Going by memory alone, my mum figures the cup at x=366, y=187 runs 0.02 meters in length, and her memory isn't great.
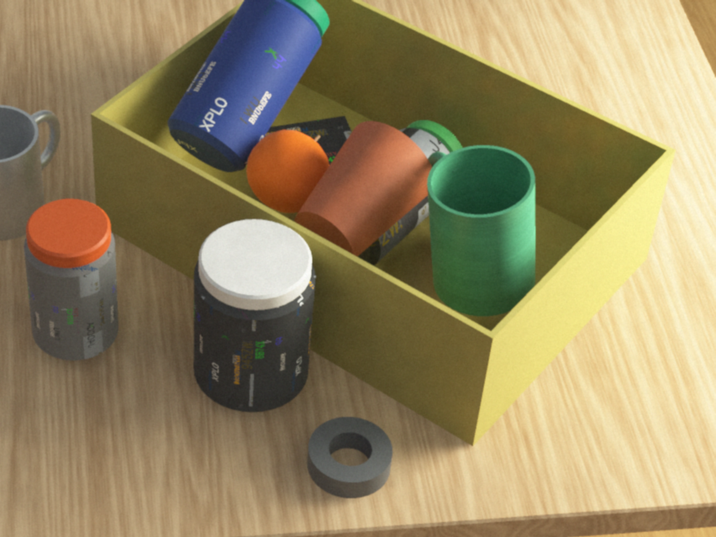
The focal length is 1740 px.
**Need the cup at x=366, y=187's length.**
Approximately 0.1 meters

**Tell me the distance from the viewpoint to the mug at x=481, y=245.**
Approximately 1.28 meters

